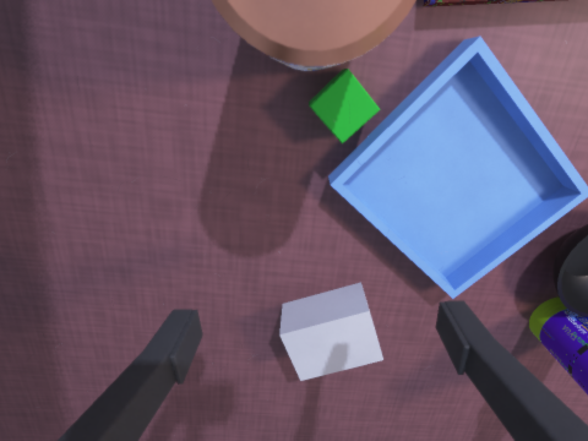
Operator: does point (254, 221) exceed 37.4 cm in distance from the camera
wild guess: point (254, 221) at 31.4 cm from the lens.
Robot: No.
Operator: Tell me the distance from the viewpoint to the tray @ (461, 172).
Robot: 22.6 cm.
